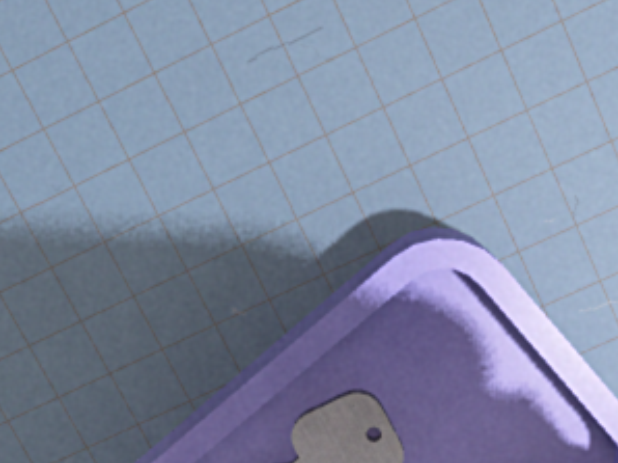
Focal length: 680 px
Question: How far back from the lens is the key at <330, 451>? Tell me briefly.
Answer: That's 0.171m.

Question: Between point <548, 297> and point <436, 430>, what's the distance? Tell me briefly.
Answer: About 0.044m, straight-line.

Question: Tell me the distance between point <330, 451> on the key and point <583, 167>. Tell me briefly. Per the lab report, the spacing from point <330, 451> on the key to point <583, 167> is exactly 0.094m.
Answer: It's 0.094m.

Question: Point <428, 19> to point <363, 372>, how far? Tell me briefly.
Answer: Straight line: 0.087m.

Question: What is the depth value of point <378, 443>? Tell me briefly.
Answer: 0.169m.

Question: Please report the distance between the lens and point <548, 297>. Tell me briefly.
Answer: 0.166m.

